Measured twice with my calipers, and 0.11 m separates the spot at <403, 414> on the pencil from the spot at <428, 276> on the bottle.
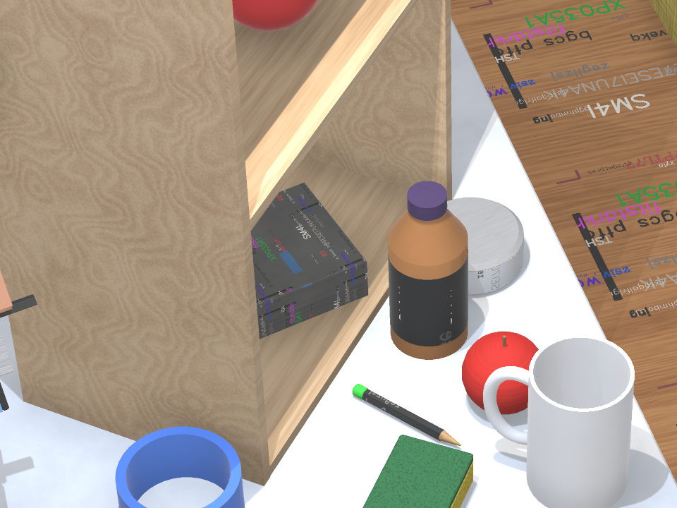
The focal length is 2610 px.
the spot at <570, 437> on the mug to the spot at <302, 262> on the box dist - 0.3 m
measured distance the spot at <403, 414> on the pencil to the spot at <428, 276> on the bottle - 0.11 m
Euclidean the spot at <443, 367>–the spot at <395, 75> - 0.24 m
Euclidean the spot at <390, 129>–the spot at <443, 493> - 0.37 m
